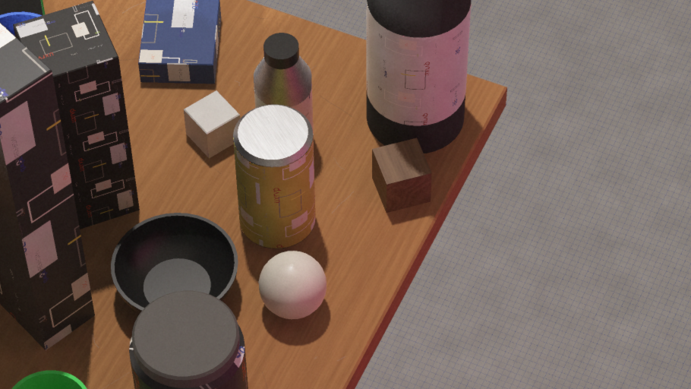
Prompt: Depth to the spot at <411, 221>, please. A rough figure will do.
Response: about 186 cm

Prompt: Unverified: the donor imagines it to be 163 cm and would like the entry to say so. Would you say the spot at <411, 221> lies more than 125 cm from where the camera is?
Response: yes

